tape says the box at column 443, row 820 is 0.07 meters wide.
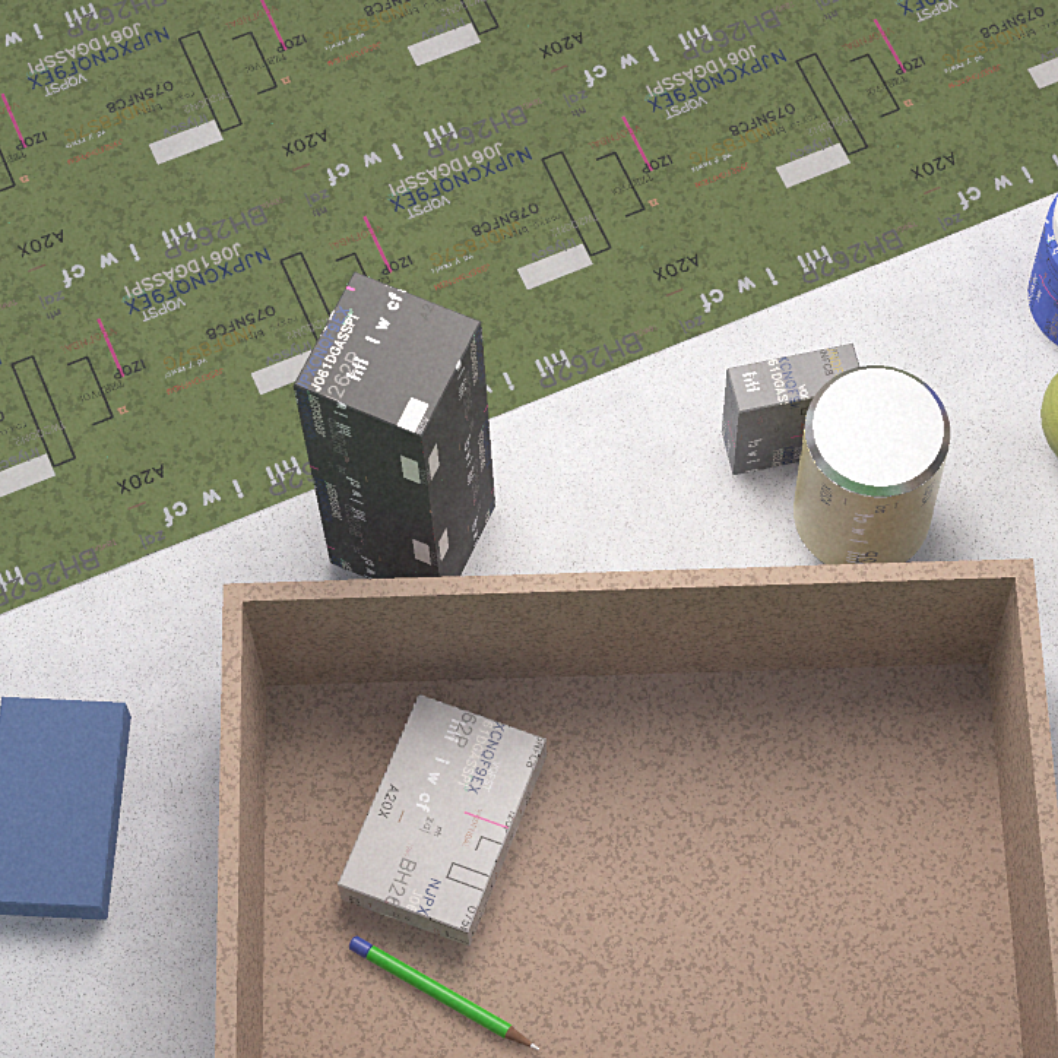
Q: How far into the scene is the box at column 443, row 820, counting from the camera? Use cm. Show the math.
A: Physical span = 7.0 cm, as given
Edge pixels: (377, 792), (509, 845)
Span in the image = √((509 - 377)² + (845 - 792)²) = 142 px
Focal length ≈ 3030 px
Distance = focal length · physical span / span in the image = 3030 · 7.0 / 142 = 149.4 cm
